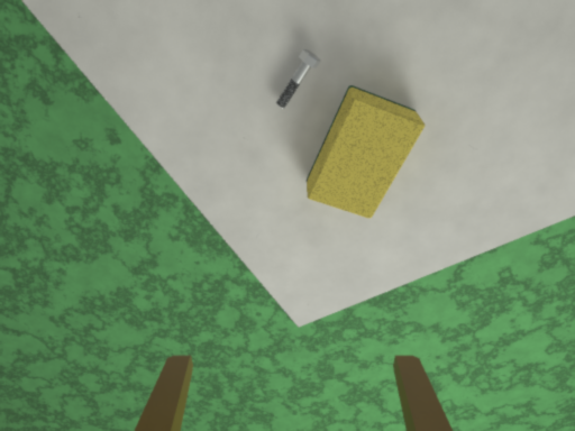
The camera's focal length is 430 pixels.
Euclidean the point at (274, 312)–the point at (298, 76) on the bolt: 1541 mm
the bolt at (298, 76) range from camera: 369 mm
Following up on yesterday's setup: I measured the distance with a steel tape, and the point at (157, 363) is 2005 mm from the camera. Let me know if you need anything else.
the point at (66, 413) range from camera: 2238 mm
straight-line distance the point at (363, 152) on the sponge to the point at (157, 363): 1907 mm
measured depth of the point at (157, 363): 2005 mm
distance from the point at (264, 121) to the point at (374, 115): 104 mm
